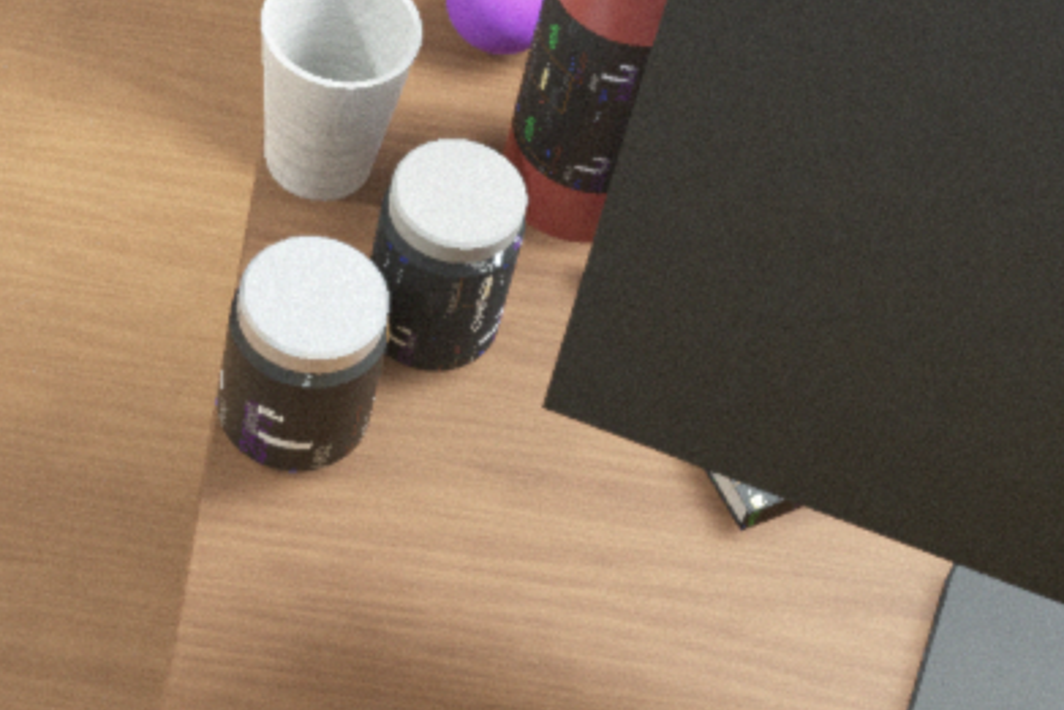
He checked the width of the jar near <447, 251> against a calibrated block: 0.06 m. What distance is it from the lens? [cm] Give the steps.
True span = 6.0 cm (from the question)
Opposite edges: (376, 238), (513, 272)
Apparent span = √((513 − 376)² + (272 − 238)²) = 141 px
Focal length ≈ 2970 px
Distance from the camera = focal length × true span / apparent span = 2970 × 6.0 / 141 = 126.4 cm
